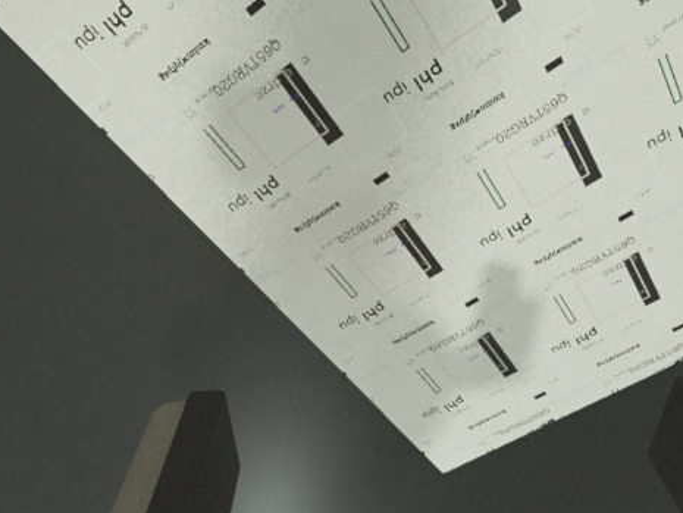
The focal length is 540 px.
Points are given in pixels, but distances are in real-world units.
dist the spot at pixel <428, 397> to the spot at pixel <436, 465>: 55 millimeters.
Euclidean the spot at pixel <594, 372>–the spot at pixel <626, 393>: 27 millimeters.
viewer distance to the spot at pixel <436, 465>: 305 millimeters.
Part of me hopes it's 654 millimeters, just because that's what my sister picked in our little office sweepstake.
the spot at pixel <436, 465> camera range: 305 millimeters.
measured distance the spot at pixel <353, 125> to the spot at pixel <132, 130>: 81 millimeters.
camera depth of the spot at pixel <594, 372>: 270 millimeters.
